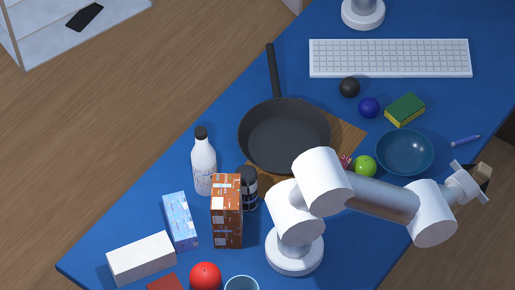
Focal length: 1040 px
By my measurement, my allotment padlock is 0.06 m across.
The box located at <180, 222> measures 0.06 m across.
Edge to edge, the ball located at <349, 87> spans 0.05 m.
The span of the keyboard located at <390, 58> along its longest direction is 0.43 m.
